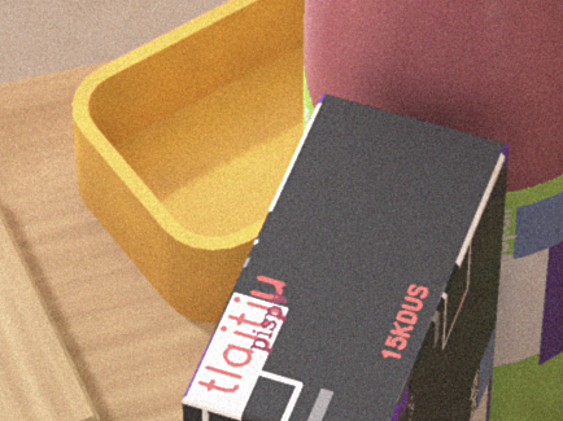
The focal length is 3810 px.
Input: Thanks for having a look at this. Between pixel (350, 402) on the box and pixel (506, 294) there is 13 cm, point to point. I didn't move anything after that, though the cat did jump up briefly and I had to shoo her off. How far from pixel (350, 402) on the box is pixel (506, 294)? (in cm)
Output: 13 centimetres
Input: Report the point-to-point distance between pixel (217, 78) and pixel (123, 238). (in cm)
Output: 6.3 centimetres
